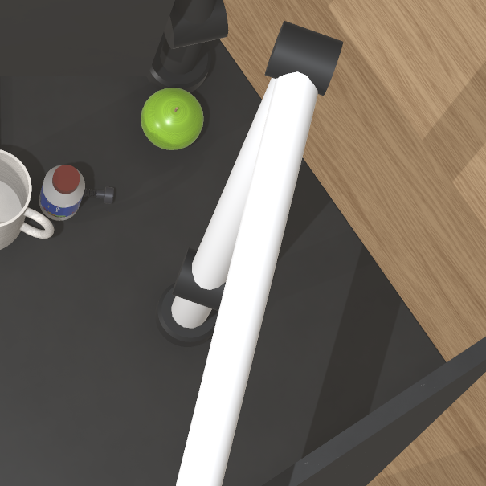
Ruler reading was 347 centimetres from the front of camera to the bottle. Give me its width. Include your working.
Distance ≈ 347.0 cm (as stated)
Opposite edges: (42, 186), (81, 199)
Size in the image = √((81 − 42)² + (199 − 186)²) = 41 px
Focal length ≈ 3120 px
True size = distance × size in the image / focal length = 347.0 × 41 / 3120 = 4.6 cm
